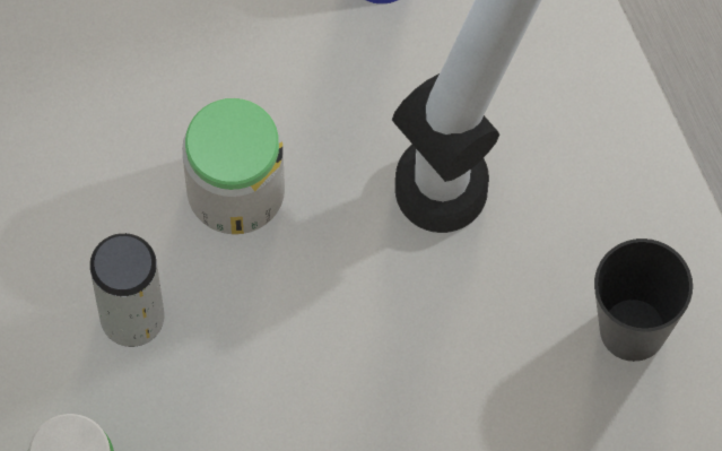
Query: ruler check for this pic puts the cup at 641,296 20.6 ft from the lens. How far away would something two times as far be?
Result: 41.2 ft.
